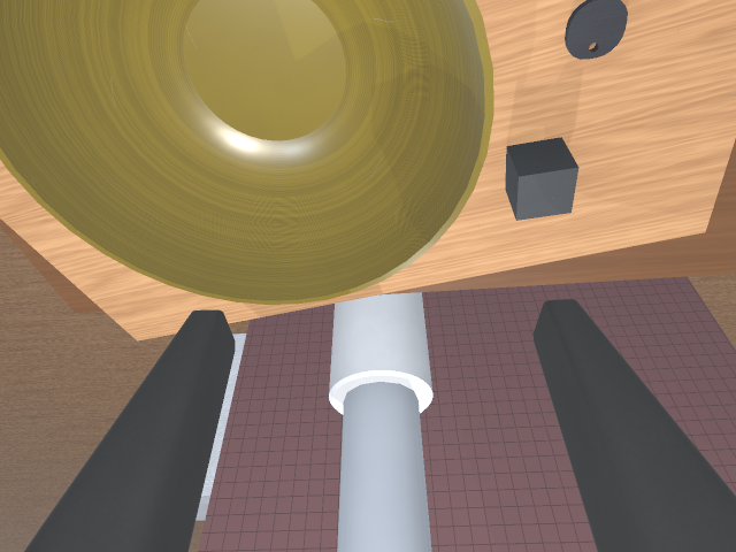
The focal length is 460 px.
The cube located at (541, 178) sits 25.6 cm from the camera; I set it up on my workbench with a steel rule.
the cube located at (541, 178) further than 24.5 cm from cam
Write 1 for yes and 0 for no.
1
